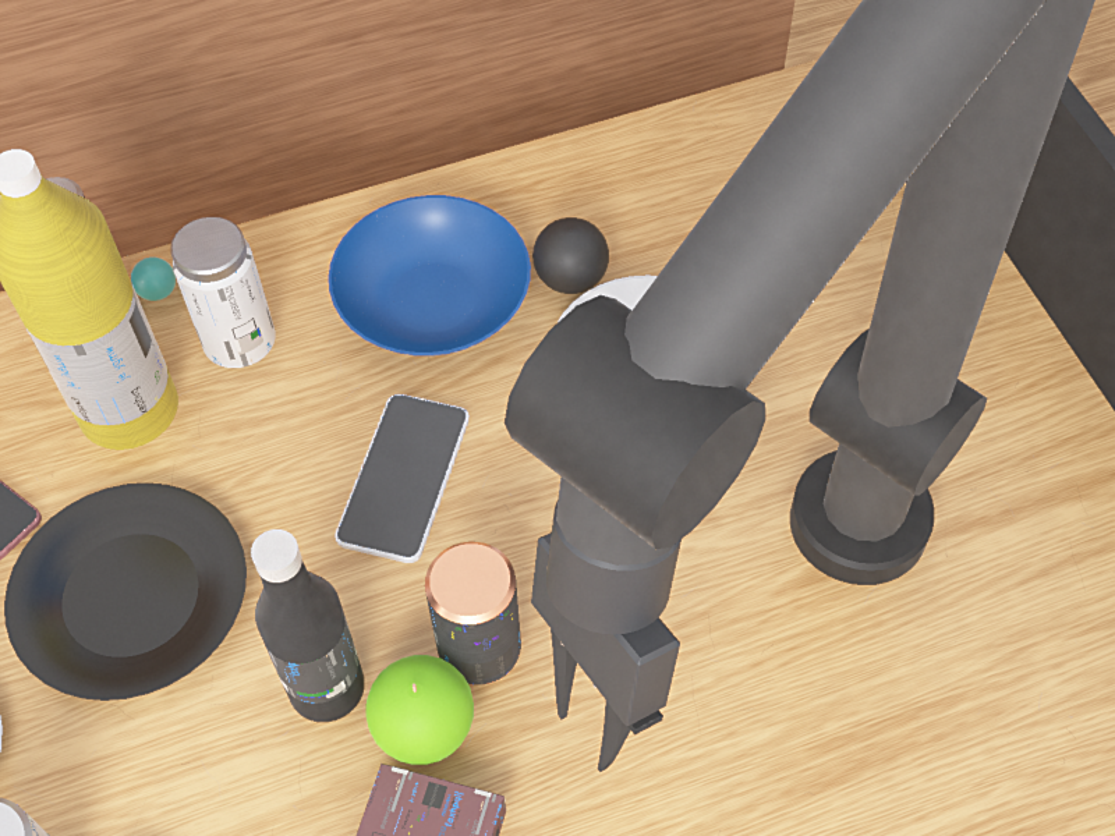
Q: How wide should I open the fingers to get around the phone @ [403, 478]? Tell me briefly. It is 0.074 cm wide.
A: I think there's been a mix-up: it looks like 0.074 metres, not 0.074 cm.
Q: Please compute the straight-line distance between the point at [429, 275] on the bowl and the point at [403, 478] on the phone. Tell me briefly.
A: Roughly 0.22 metres in a straight line.
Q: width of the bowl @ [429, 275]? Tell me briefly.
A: It measures about 0.18 metres.
